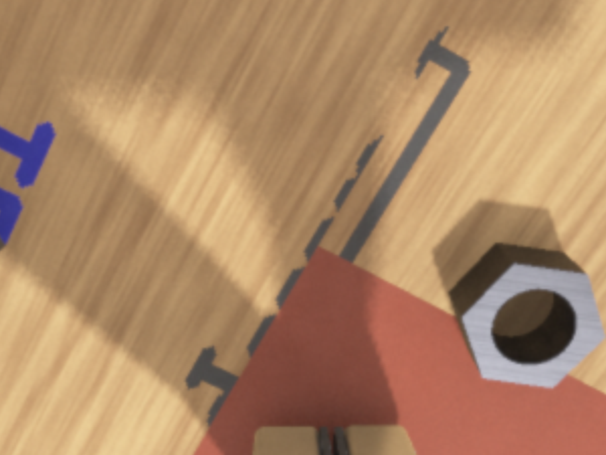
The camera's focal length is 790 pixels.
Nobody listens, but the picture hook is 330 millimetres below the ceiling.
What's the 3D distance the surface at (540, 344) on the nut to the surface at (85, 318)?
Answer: 62 millimetres
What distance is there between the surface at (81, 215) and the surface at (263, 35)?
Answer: 34 millimetres
